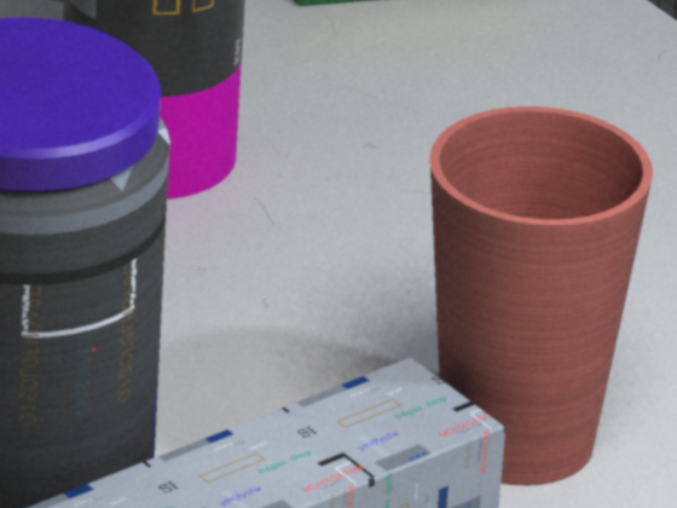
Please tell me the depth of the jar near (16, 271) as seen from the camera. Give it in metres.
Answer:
~1.84 meters
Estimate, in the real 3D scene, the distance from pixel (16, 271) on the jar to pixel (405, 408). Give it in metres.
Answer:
~0.15 meters
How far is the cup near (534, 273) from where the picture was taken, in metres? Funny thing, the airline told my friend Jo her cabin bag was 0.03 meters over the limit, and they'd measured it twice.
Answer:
~1.91 meters
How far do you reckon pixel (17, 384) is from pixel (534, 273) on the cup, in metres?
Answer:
~0.16 meters
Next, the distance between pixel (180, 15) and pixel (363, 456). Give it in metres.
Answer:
~0.21 meters
